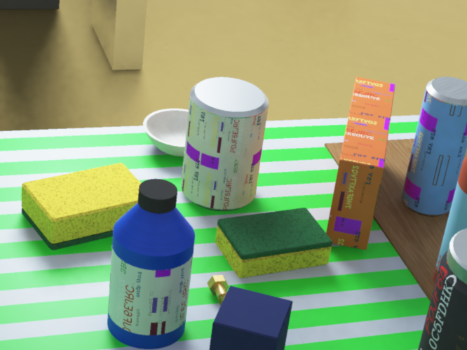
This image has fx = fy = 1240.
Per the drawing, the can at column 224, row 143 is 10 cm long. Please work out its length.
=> 10 cm.
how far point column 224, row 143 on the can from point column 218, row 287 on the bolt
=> 11.8 cm.
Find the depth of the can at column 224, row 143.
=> 90.5 cm.
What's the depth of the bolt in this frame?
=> 85.1 cm.
